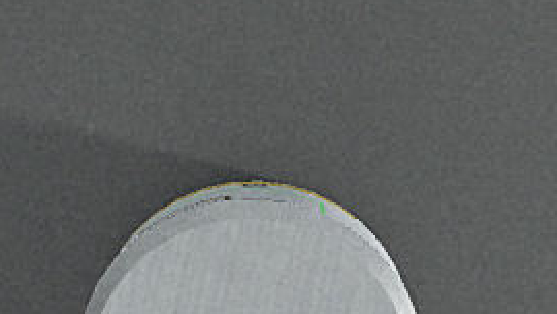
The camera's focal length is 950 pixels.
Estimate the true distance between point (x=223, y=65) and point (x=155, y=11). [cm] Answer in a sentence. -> The straight-line distance between point (x=223, y=65) and point (x=155, y=11) is 2.2 centimeters.
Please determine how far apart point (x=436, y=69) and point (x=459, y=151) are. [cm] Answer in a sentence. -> The segment joining point (x=436, y=69) and point (x=459, y=151) has a length of 2.3 centimeters.
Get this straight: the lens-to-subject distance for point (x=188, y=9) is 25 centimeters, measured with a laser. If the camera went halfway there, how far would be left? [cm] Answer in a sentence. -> That comes to 12.5 centimeters.
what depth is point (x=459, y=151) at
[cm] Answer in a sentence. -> The range from the camera to point (x=459, y=151) is 25.5 centimeters.
